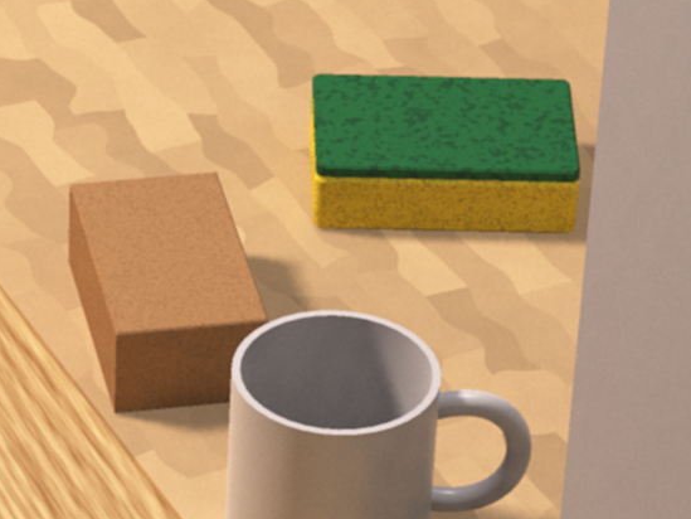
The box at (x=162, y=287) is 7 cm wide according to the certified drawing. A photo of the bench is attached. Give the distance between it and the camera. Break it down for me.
Physical size ≈ 7.0 cm, as given
Edges: (85, 313), (248, 263)
Size in the image = √((248 - 85)² + (313 - 263)²) = 170 px
Focal length ≈ 4940 px
Depth = focal length × physical size / size in the image = 4940 × 7.0 / 170 = 203.4 cm
